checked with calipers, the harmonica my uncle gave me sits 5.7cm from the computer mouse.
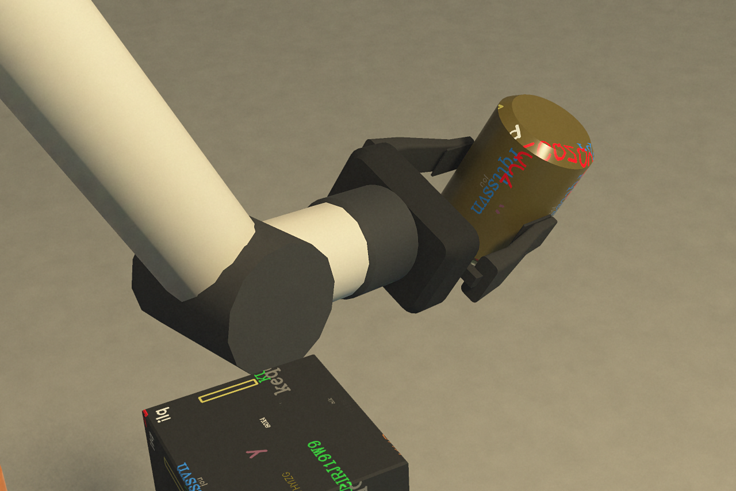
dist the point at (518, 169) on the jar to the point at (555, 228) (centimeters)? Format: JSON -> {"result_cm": 157.1}
